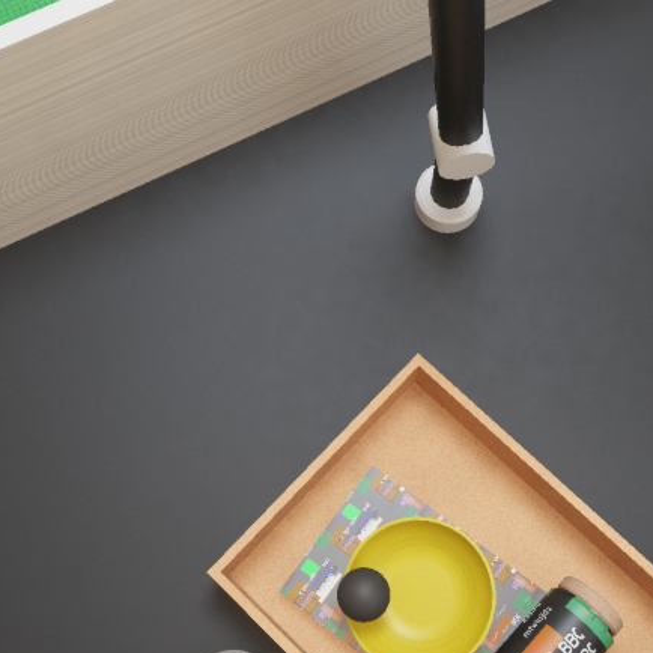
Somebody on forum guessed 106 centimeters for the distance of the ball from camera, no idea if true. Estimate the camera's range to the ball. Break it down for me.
Physical span ≈ 5.0 cm
Endpoints: (337, 595), (390, 595)
Span in the image = 390 − 337 = 53 px
Focal length ≈ 980 px
Depth = focal length × physical span / span in the image = 980 × 5.0 / 53 = 92.5 cm
